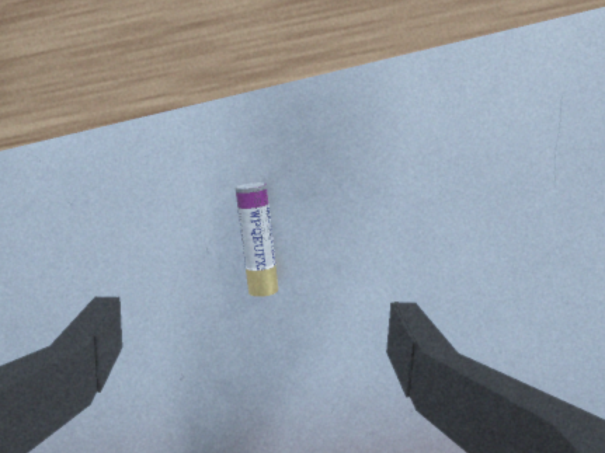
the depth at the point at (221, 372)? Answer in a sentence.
It's 345 millimetres away.

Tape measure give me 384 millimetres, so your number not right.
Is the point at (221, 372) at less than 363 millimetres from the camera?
no

